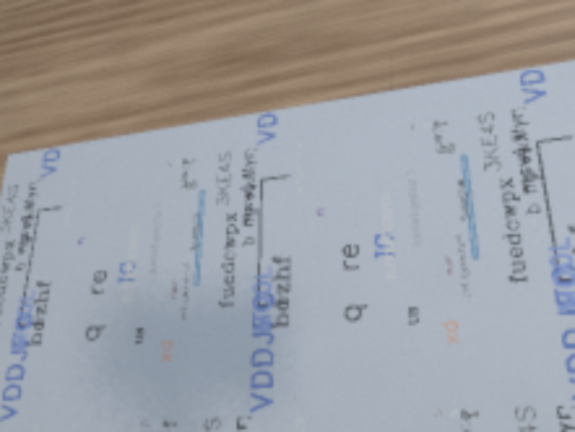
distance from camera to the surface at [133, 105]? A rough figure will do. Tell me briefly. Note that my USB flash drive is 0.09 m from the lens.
About 0.26 m from the camera.

